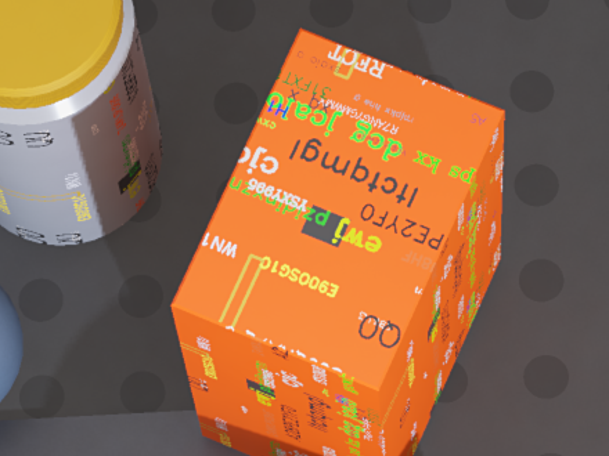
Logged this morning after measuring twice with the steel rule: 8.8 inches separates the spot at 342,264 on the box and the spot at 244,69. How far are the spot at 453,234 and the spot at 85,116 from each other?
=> Straight line: 5.5 inches.
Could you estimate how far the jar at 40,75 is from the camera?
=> 54.4 inches.
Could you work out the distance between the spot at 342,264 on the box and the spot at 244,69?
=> I get 8.8 inches.
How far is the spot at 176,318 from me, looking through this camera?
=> The depth is 53.6 inches.
